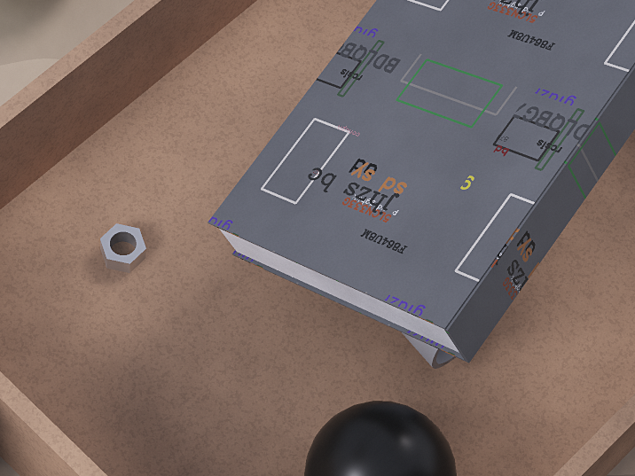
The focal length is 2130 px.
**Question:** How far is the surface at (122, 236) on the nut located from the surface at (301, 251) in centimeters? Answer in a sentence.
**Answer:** They're about 12.6 centimeters apart.

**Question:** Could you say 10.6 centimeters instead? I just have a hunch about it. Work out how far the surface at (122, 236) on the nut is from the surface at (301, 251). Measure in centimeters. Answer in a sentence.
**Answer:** That's roughly 12.6 centimeters.

